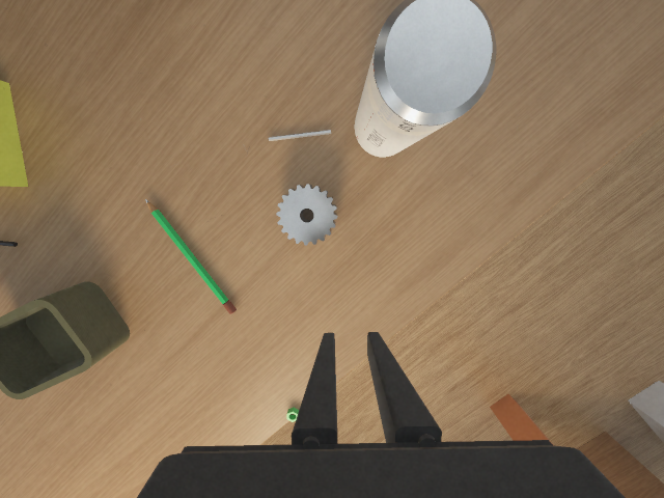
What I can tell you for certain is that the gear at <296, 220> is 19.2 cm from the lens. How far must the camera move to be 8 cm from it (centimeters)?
11.2 cm
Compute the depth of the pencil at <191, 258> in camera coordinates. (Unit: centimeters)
21.2 cm
